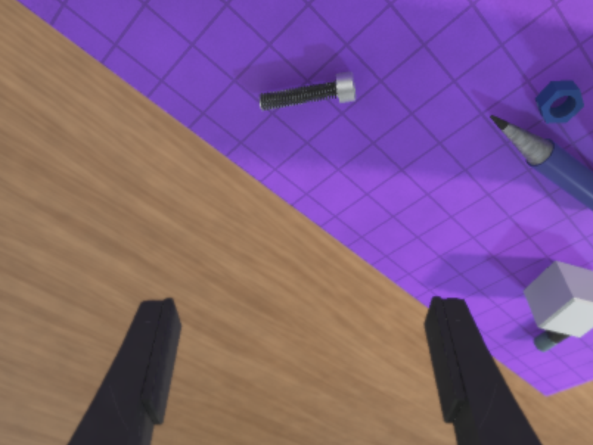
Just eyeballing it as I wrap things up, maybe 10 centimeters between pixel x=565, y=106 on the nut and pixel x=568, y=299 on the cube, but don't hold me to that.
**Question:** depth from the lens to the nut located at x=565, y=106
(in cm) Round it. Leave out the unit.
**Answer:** 22

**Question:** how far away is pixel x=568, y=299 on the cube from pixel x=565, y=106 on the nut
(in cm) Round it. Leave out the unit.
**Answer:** 11

